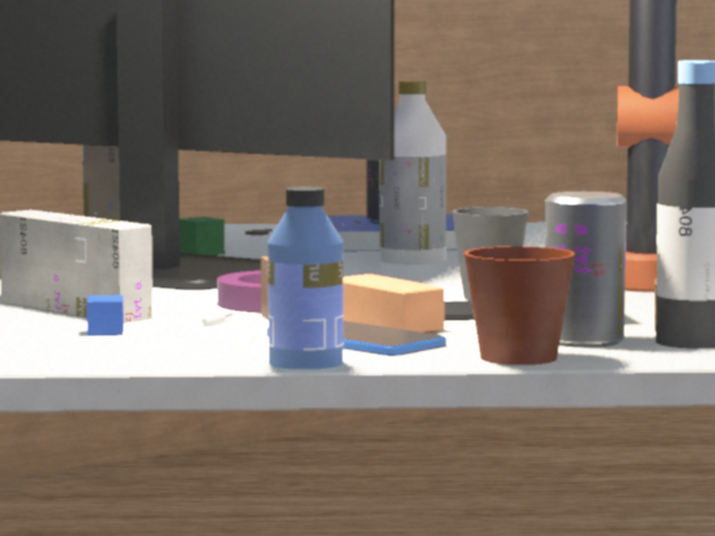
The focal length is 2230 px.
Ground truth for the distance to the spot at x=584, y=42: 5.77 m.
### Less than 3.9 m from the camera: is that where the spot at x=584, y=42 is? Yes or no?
No.

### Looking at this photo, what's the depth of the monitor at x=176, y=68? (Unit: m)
About 2.2 m.

